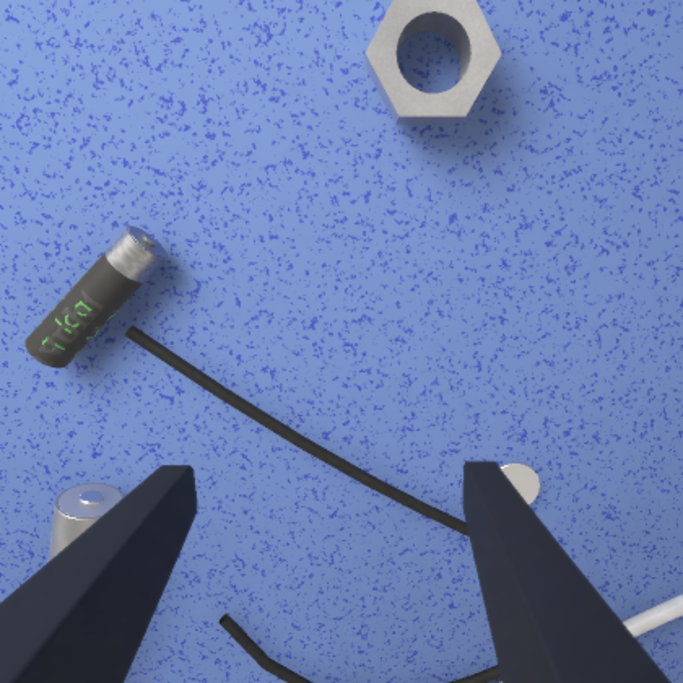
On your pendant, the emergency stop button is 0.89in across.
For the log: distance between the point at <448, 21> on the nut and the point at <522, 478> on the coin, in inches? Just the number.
5.9
